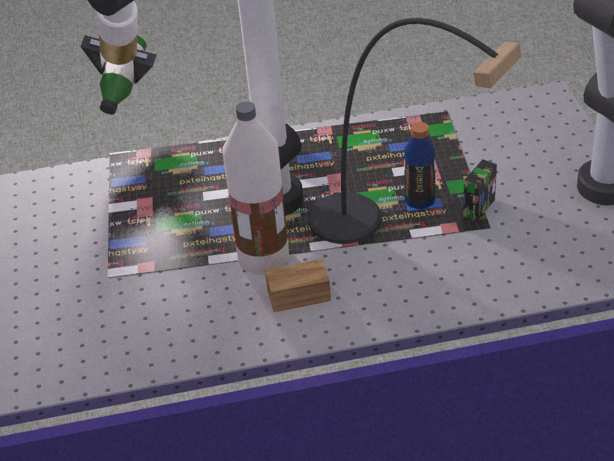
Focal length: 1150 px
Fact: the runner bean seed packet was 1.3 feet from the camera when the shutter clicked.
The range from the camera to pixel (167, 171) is 7 feet.
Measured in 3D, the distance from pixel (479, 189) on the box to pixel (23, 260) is 3 feet.
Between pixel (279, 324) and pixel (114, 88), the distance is 2 feet.
